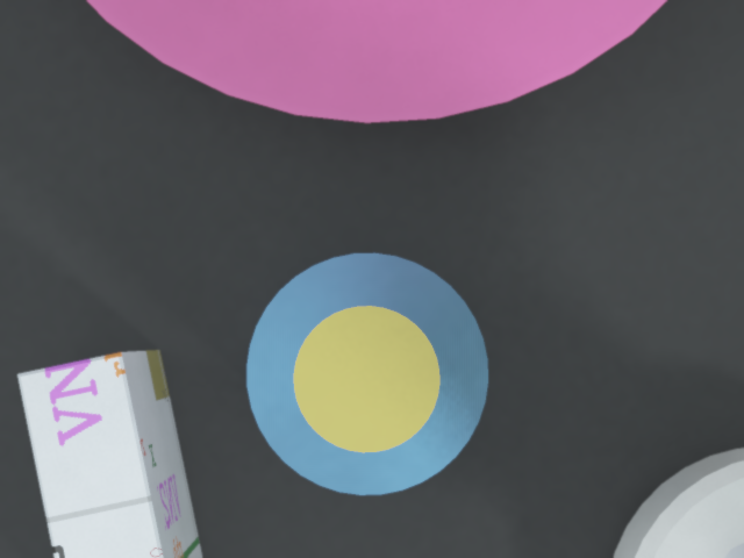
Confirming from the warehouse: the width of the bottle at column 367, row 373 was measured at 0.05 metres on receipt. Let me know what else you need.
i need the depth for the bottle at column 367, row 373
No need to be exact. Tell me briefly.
0.27 metres.
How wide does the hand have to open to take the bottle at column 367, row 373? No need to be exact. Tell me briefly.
0.05 metres wide.
